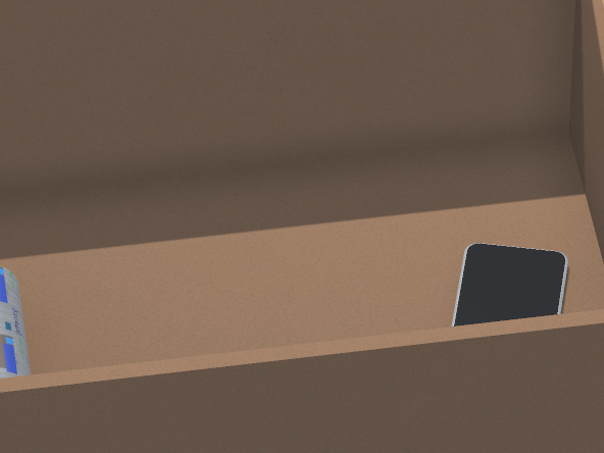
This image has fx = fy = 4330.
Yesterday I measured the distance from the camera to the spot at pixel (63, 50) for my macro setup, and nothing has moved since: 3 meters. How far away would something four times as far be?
12 meters
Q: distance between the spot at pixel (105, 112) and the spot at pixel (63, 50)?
0.07 meters
